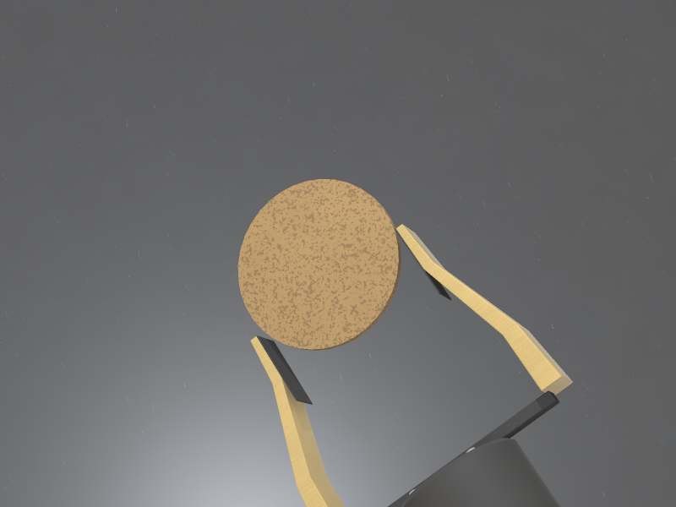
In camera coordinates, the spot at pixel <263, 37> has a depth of 1854 millimeters.
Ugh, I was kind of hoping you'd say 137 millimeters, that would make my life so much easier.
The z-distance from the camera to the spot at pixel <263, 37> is 1854 millimeters.
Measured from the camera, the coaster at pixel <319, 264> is 690 millimeters away.
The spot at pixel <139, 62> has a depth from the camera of 1834 millimeters.
